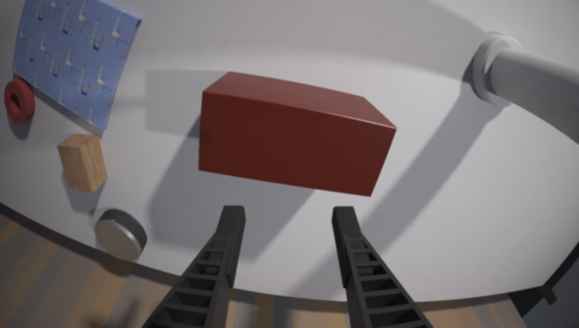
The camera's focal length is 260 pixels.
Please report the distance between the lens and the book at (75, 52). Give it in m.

I'd estimate 0.215 m.

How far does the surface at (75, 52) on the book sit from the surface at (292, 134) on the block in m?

~0.277 m

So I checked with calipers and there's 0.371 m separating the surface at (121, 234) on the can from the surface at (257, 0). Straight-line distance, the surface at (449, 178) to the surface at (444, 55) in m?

Straight line: 0.181 m.

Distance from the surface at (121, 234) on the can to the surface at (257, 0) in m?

Based on your figure, 0.371 m.

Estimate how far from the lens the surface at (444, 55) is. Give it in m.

The depth is 0.256 m.

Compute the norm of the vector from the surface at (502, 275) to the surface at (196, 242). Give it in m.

It comes to 0.752 m.

